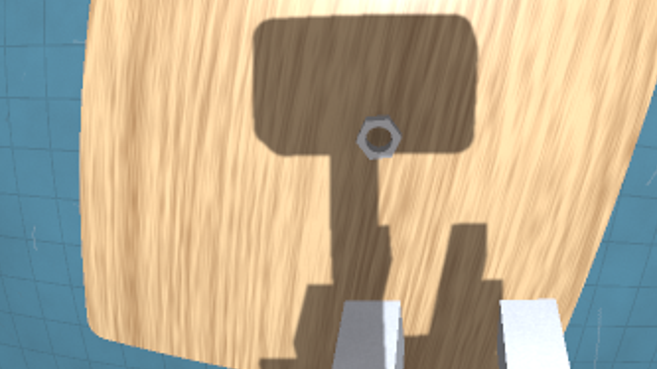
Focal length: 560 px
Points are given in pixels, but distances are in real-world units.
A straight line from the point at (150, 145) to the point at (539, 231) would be 7.1 inches long.
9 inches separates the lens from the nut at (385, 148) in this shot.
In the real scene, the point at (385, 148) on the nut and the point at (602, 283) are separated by 5.1 inches, point to point.
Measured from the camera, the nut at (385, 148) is 9 inches away.
